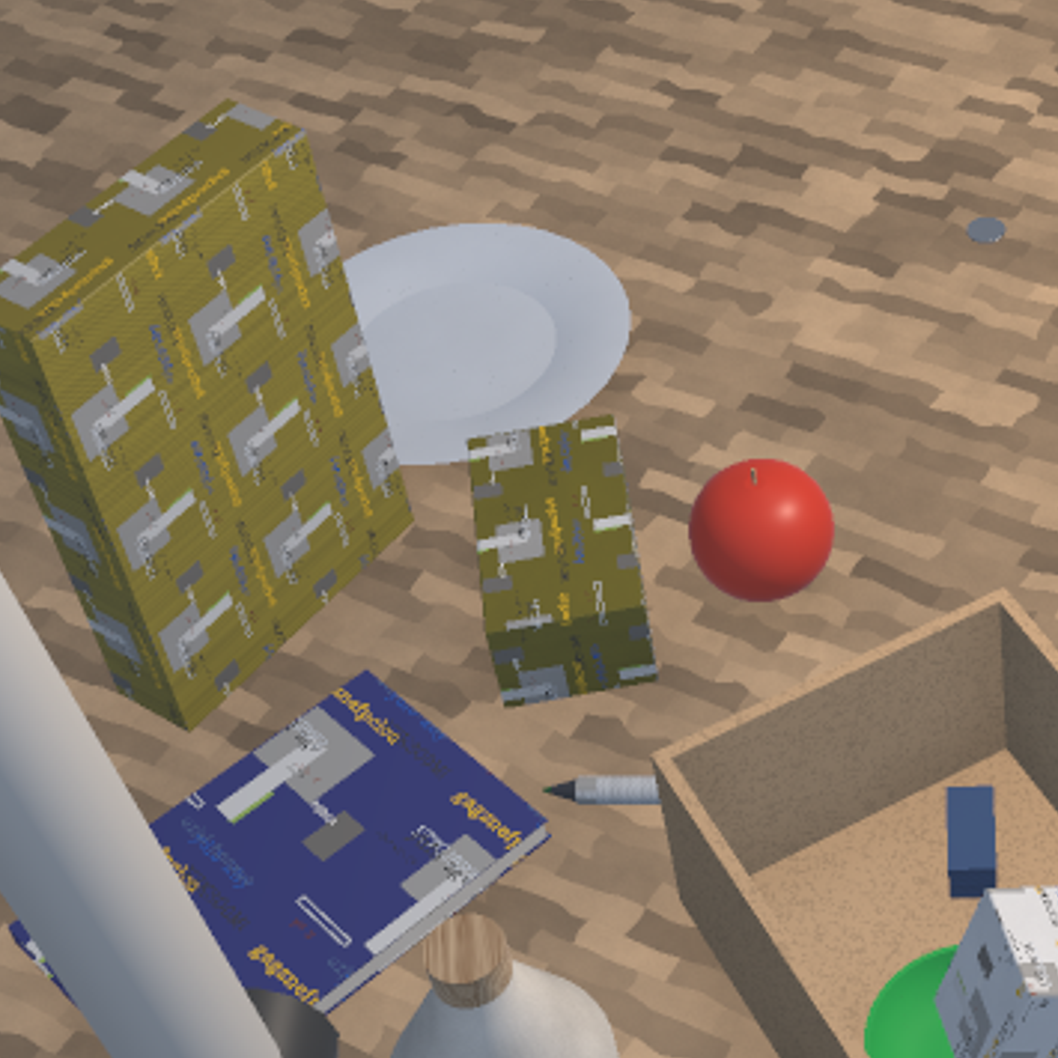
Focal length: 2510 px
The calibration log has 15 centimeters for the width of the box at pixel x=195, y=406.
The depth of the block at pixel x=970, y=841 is 97 centimeters.
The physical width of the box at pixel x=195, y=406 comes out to 15 centimeters.
